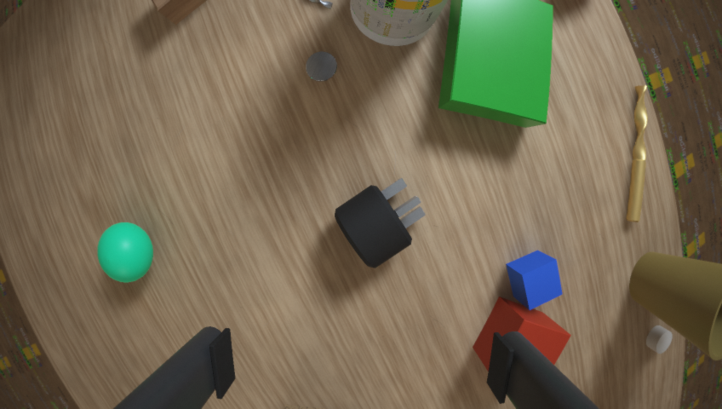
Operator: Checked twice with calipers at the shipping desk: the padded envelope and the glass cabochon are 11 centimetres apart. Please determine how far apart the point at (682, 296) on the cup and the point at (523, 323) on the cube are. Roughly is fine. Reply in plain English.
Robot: Going straight from the point at (682, 296) on the cup to the point at (523, 323) on the cube covers 13 centimetres.
